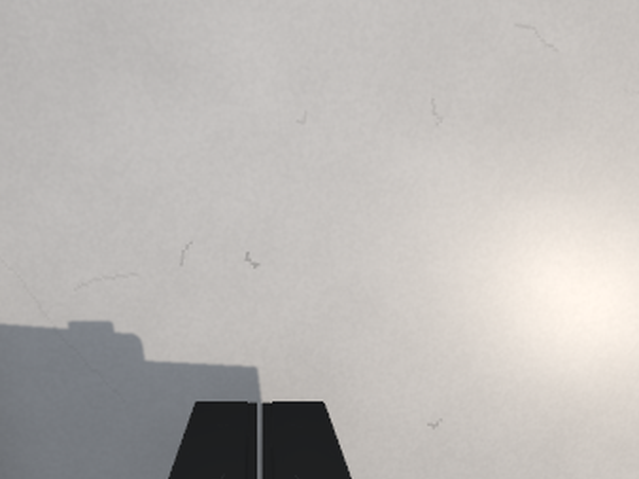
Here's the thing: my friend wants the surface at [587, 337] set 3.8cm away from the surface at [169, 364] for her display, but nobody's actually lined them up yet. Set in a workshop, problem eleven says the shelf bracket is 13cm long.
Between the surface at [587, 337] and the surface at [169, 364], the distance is 6.6cm.
